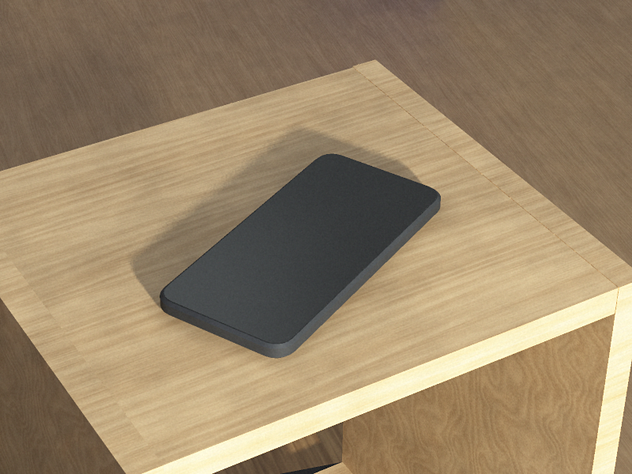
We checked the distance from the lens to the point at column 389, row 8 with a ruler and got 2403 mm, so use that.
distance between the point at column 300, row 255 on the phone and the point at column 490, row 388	140 mm
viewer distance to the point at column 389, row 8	2403 mm
